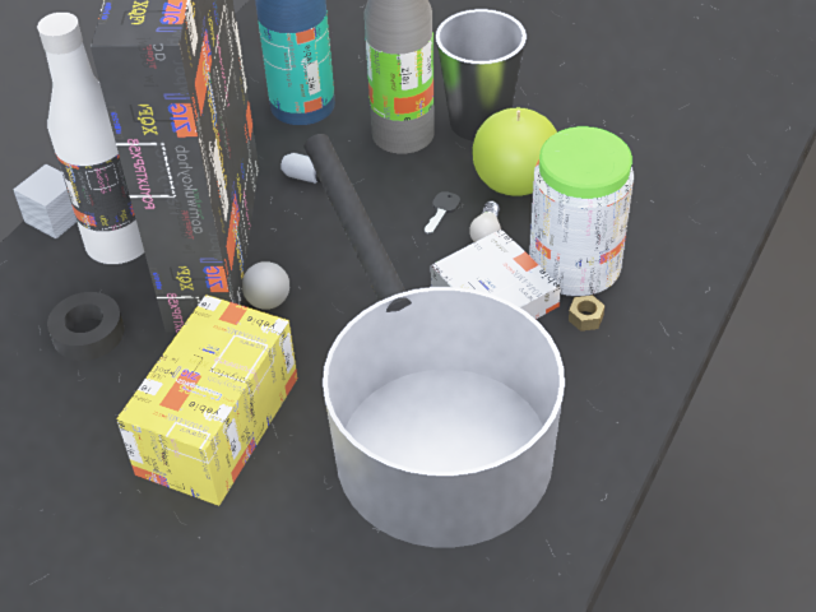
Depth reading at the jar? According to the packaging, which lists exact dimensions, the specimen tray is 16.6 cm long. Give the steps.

Real span ~ 14.0 cm
Edges: (574, 295), (587, 127)
Span in the image = sqrt((587 - 574)**2 + (295 - 127)**2) = 169 px
Focal length ~ 1260 px
Distance = focal length * real span / span in the image = 1260 * 14.0 / 169 = 104.4 cm
